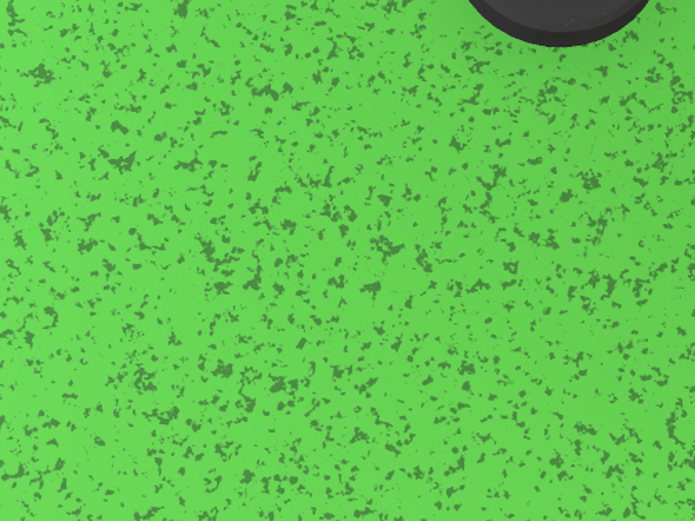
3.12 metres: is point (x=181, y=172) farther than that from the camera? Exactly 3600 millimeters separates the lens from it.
yep
